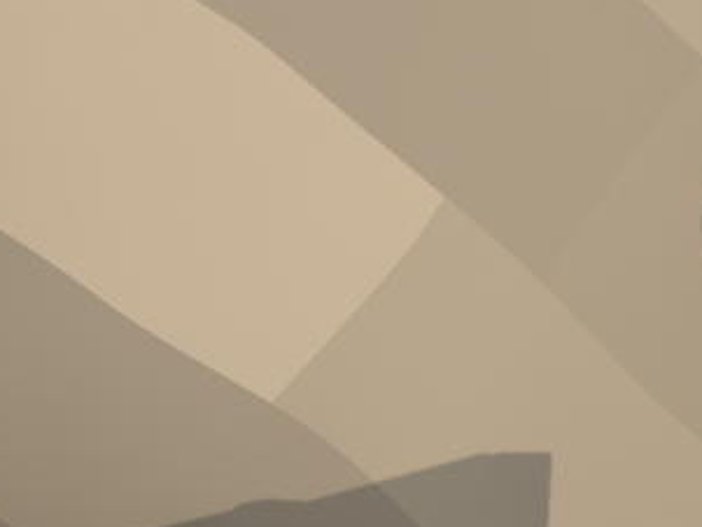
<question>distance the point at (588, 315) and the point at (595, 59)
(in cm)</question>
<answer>Somewhere around 3.7 cm.</answer>
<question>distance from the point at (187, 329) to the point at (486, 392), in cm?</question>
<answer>roughly 4.6 cm</answer>
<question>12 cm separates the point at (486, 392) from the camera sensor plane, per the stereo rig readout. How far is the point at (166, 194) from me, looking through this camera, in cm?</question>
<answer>It's 10.8 cm away.</answer>
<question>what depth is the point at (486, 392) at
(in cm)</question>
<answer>That's given as 12 cm.</answer>
